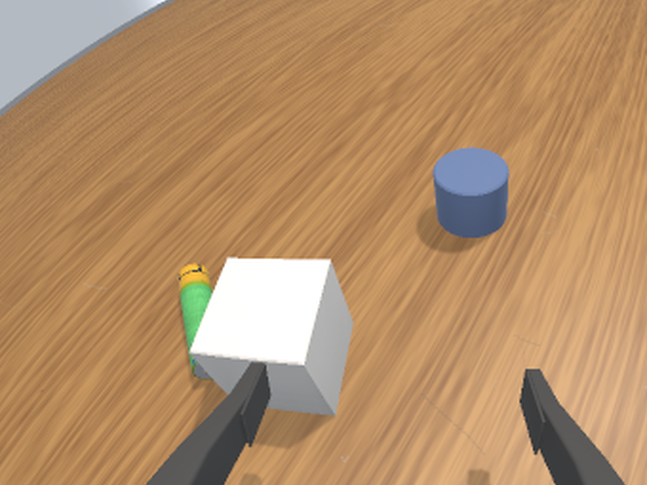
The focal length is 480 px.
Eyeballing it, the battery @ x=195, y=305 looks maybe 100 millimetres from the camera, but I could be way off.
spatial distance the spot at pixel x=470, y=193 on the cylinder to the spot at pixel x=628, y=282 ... 94 millimetres
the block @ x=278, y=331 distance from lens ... 177 millimetres
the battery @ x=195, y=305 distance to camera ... 239 millimetres
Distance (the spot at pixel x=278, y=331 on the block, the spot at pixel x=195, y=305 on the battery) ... 79 millimetres
